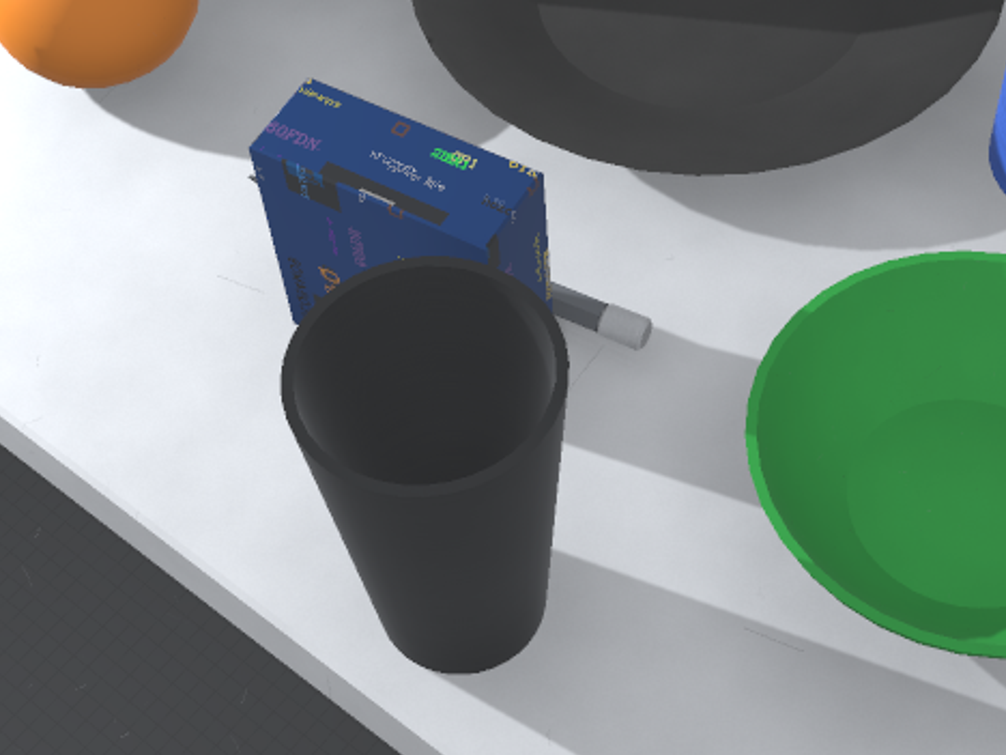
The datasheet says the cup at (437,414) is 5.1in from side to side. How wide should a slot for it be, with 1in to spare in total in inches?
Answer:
6.1in
